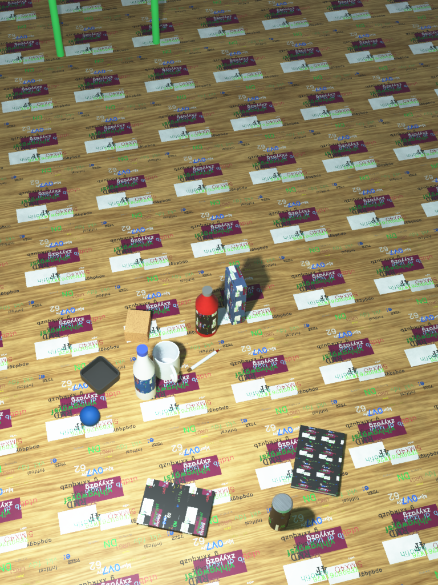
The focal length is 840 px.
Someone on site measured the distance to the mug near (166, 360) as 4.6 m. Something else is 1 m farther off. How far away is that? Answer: 5.6 m
